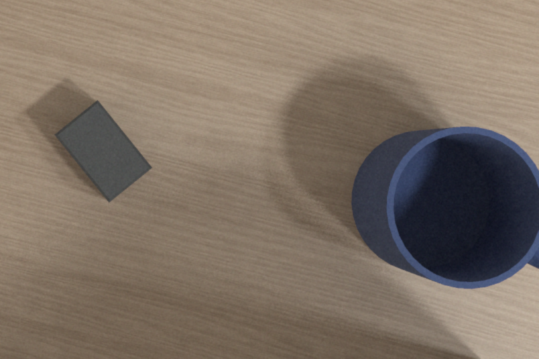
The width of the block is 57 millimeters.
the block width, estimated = 57 millimeters
